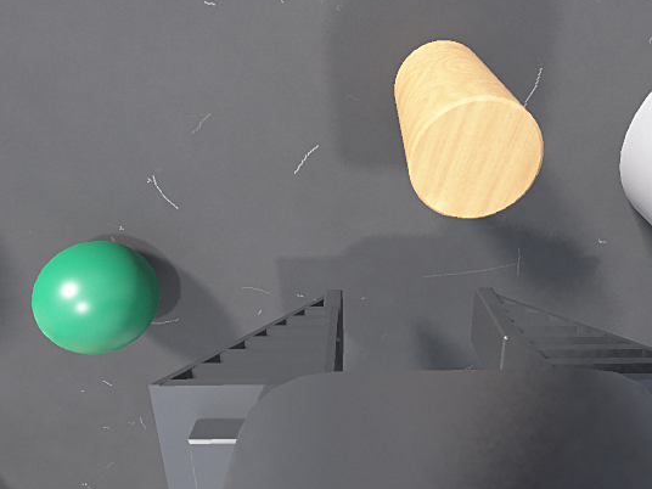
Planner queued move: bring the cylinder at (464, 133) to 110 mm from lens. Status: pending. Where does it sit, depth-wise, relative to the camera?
Roughly 89 mm.
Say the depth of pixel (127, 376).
225 mm, roughly.
